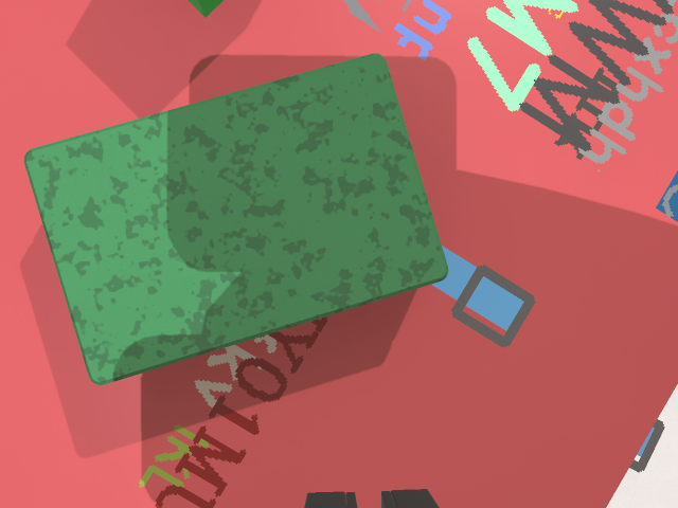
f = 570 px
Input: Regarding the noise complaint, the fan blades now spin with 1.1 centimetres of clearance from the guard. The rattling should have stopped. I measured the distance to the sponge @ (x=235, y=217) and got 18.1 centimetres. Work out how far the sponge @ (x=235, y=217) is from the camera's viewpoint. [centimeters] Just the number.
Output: 18.1
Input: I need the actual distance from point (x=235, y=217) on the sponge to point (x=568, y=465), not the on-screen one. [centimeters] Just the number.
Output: 16
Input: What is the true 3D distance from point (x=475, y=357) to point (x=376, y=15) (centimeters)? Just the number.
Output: 13.8
